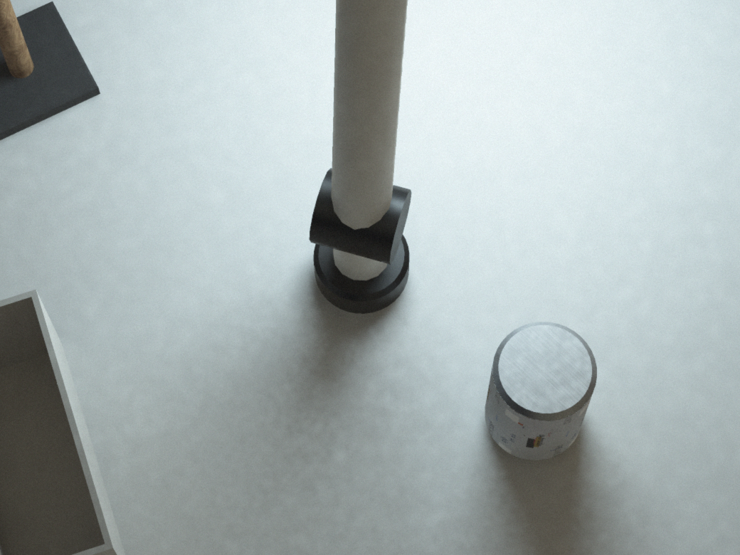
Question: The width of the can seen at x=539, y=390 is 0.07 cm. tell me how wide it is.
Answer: I think there's been a mix-up: it looks like 0.07 meters, not 0.07 cm.

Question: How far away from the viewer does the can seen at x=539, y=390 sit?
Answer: The depth is 1.31 meters.

